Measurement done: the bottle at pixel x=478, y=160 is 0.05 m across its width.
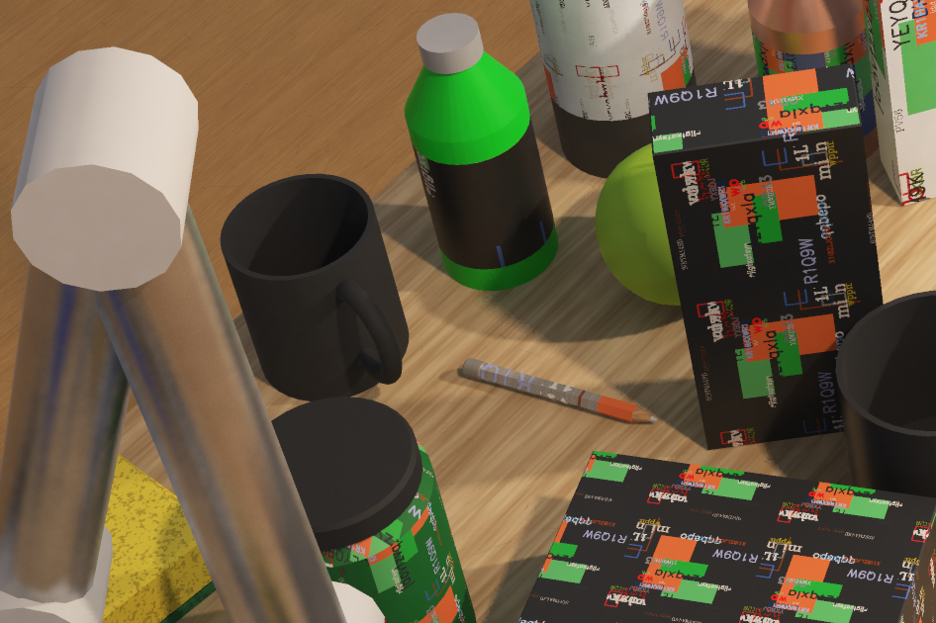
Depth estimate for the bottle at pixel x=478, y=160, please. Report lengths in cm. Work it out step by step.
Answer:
True size = 5.0 cm, as given
Opposite edges: (418, 165), (534, 136)
Size in pixels = sqrt((534 - 418)**2 + (165 - 136)**2) = 120 px
Focal length ~ 2860 px
Depth = focal length * true size / size in pixels = 2860 * 5.0 / 120 = 119.2 cm
